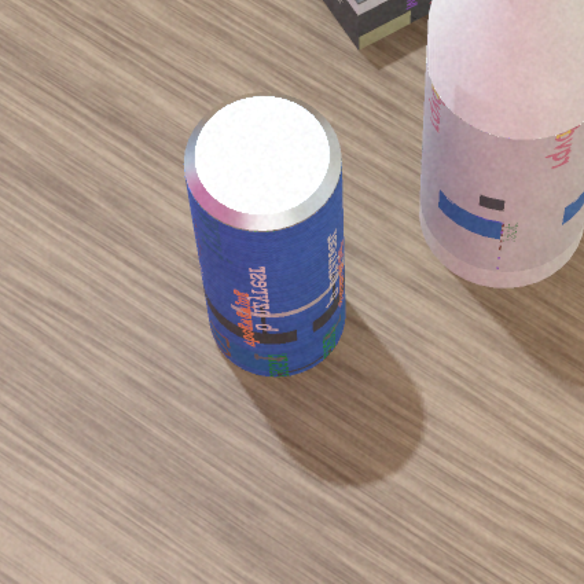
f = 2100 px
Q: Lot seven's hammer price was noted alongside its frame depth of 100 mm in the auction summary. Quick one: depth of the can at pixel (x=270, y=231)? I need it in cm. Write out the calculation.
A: Real span ≈ 5.1 cm
Opposite edges: (195, 237), (342, 232)
Span in the image = √((342 - 195)² + (237 - 232)²) = 147 px
Distance = focal length · real span / span in the image = 2100 · 5.1 / 147 = 72.9 cm
